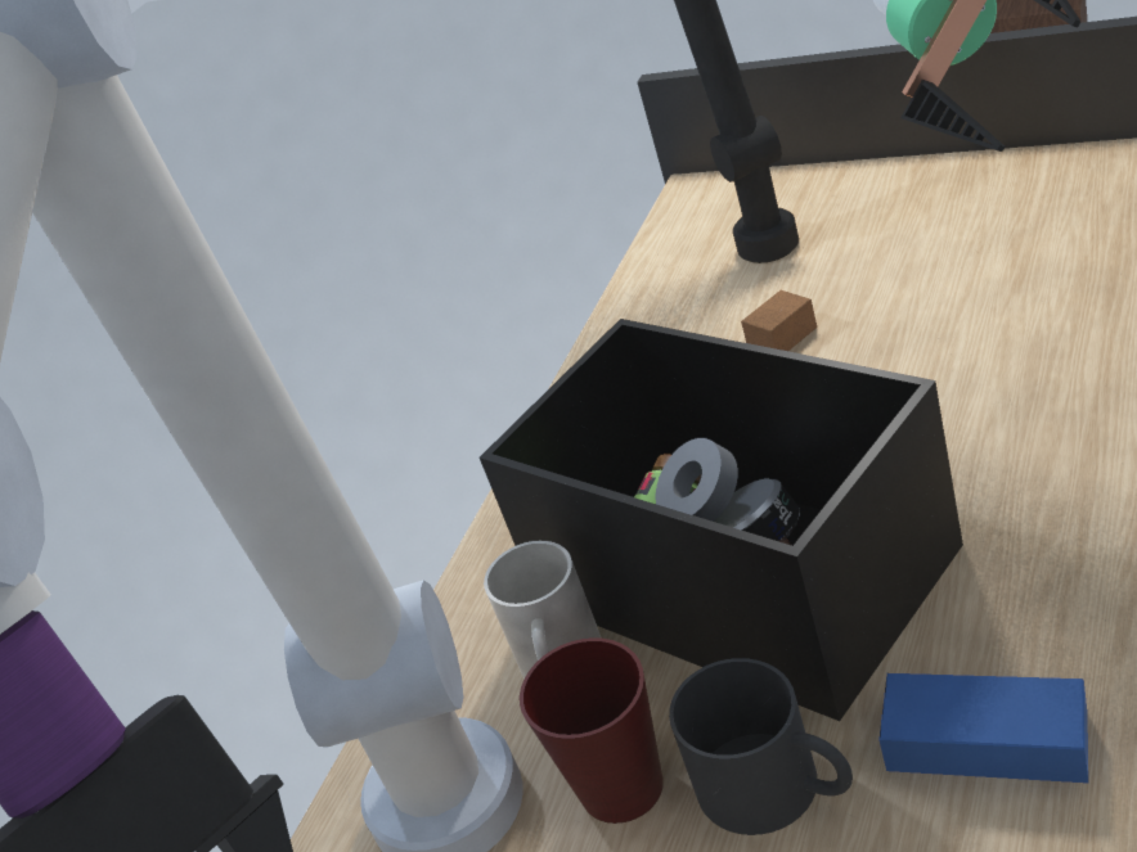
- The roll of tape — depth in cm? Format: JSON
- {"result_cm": 111.6}
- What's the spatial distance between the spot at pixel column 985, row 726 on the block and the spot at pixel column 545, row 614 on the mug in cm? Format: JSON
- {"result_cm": 32.5}
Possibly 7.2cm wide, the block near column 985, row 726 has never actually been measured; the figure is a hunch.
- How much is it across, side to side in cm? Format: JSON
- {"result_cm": 6.8}
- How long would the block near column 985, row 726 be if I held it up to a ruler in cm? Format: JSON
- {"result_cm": 13.1}
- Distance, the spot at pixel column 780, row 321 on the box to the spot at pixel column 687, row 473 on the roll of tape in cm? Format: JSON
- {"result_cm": 33}
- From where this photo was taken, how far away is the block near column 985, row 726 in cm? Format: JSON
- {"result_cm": 93.7}
